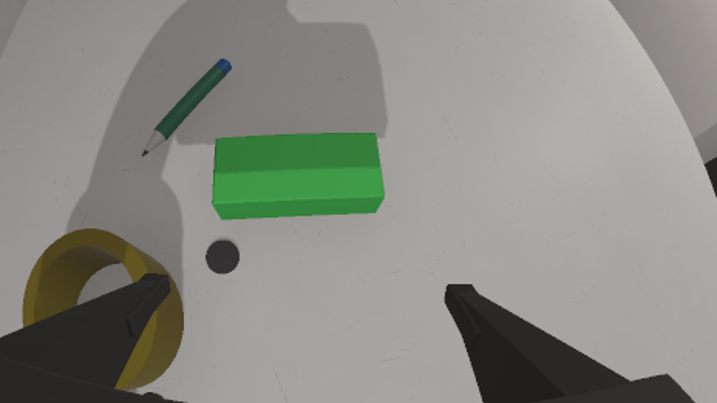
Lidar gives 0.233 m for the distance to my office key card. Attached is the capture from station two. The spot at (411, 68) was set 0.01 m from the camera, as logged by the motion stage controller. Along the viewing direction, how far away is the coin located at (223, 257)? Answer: The camera is 0.22 m from the coin located at (223, 257).
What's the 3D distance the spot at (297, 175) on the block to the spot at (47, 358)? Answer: Close to 0.173 m.
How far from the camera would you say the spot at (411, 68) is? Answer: That 0.01 m doesn't fit this picture. I'd estimate 0.306 m.
